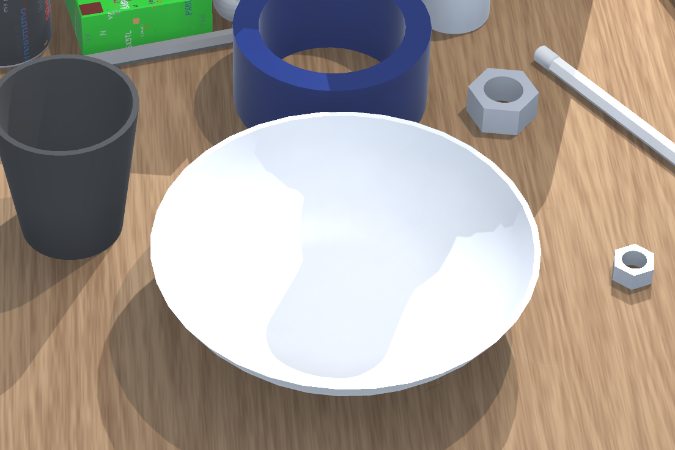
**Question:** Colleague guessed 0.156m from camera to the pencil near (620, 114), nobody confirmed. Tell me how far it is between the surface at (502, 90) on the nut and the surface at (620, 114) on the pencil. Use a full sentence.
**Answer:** In the real scene, the surface at (502, 90) on the nut and the surface at (620, 114) on the pencil are separated by 0.063m, point to point.

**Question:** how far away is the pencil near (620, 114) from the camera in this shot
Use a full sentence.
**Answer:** Measured from the camera, the pencil near (620, 114) is 1.289m away.

